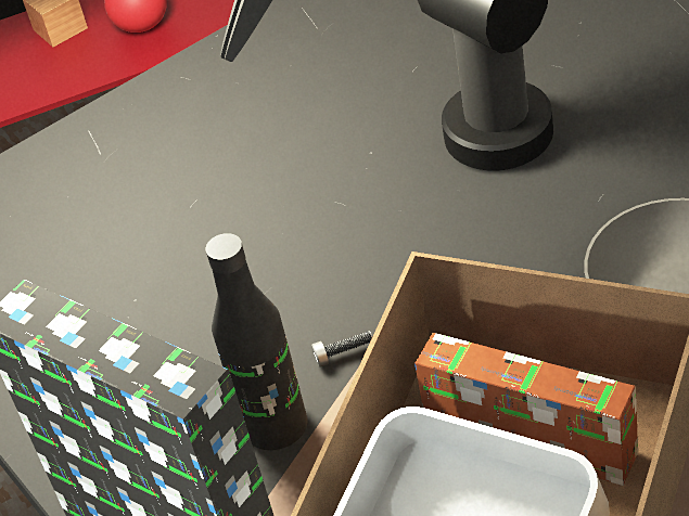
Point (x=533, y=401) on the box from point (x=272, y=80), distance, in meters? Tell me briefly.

Approximately 0.64 m.

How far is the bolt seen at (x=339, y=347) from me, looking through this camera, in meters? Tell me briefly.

Roughly 1.53 m from the viewpoint.

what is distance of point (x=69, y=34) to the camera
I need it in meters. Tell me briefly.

The depth is 2.24 m.

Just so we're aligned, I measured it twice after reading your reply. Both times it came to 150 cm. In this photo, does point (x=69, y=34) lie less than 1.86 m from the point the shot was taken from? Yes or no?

yes

